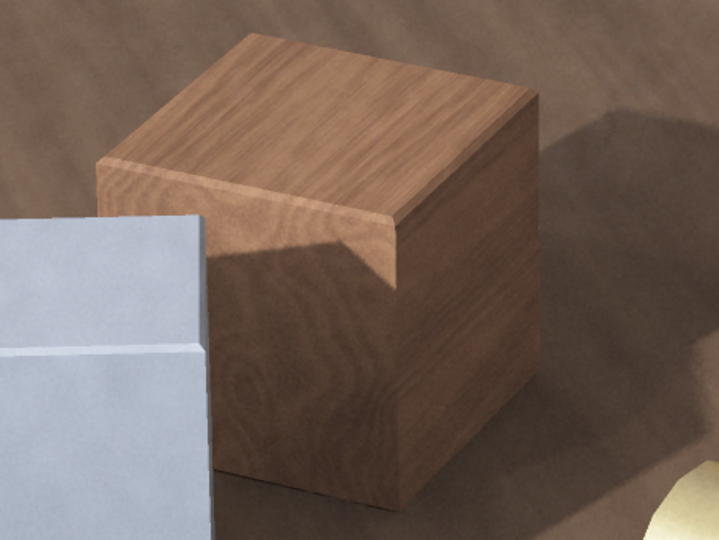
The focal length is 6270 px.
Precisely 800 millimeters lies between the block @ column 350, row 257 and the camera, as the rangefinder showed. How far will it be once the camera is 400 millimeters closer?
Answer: 400 millimeters.
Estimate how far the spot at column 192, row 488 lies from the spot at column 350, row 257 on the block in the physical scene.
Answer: 58 millimeters.
